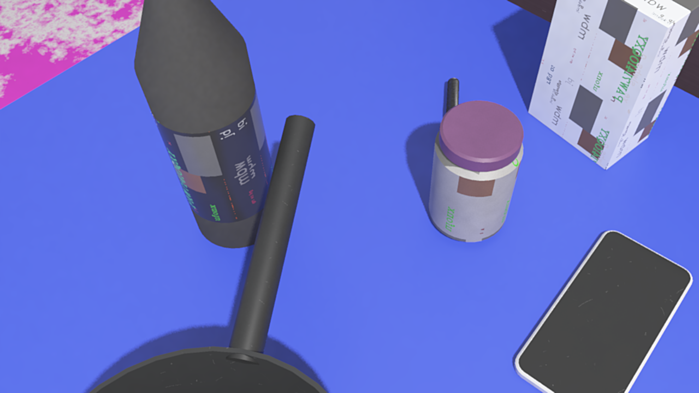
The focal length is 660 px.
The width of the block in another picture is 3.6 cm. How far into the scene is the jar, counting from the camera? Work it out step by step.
Real size: about 6.5 cm
Endpoints: (433, 160), (515, 181)
Size in the image = sqrt((515 - 433)^2 + (181 - 160)^2) = 85 px
Distance from the camera = focal length * real size / size in the image = 660 * 6.5 / 85 = 50.5 cm
